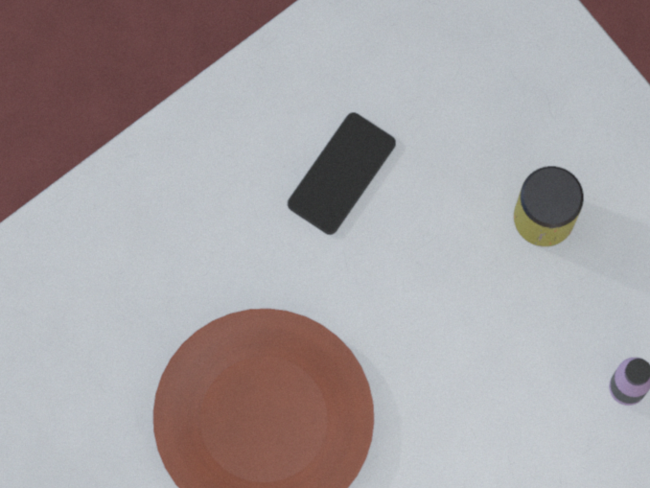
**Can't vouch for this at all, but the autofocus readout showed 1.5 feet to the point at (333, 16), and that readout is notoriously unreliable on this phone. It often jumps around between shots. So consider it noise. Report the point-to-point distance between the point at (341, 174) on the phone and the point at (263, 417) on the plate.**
The Euclidean distance from the point at (341, 174) on the phone to the point at (263, 417) on the plate measures 1 foot.

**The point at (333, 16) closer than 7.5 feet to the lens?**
no

